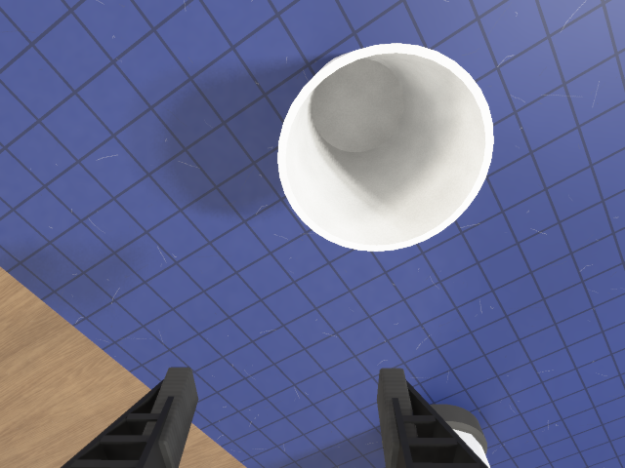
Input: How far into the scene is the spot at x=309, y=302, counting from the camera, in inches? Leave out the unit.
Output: 12.3
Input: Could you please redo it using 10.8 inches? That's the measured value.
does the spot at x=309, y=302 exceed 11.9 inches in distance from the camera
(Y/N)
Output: N
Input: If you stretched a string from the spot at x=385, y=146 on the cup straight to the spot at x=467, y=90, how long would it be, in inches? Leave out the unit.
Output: 3.2
